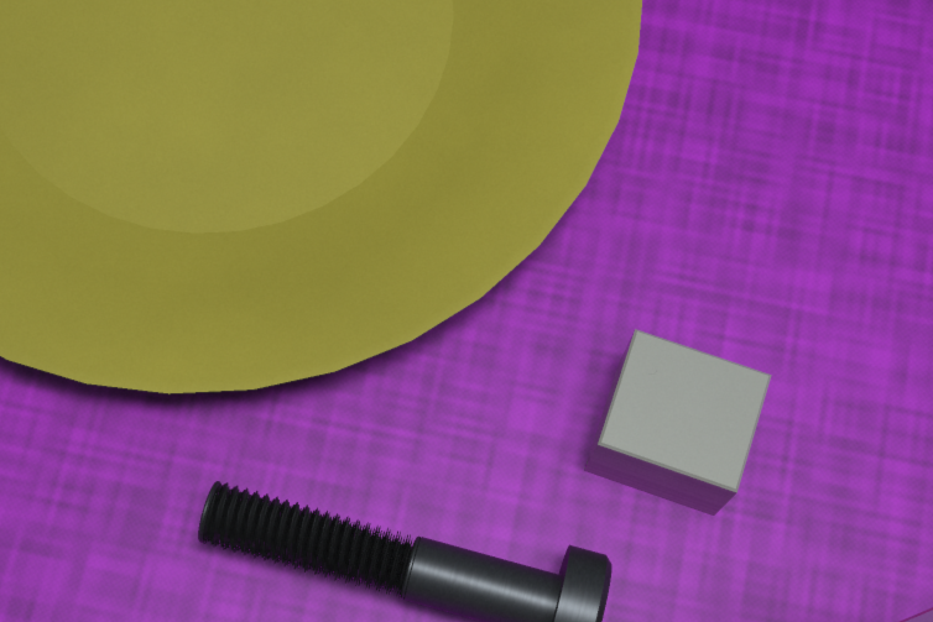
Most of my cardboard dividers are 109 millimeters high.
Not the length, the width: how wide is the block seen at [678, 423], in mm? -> 35
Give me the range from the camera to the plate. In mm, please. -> 436
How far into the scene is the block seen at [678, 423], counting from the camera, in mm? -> 376
